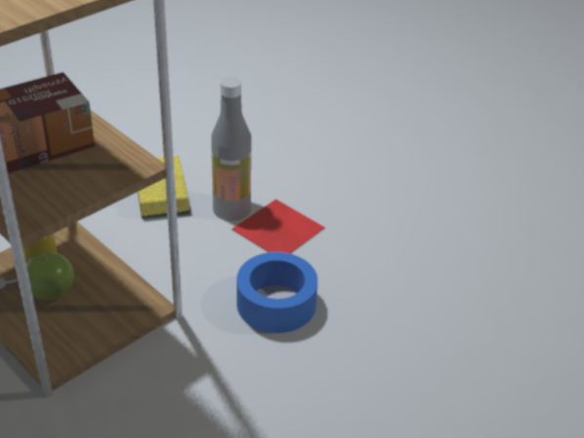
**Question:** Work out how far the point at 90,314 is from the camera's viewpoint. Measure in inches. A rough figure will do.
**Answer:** 47 inches

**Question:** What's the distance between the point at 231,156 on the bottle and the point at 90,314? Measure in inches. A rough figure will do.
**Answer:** 12 inches

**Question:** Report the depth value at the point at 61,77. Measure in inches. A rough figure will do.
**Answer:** 43 inches

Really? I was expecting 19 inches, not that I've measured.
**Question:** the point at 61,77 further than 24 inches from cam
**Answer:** yes

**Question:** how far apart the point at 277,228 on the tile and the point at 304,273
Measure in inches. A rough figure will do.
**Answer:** 6 inches

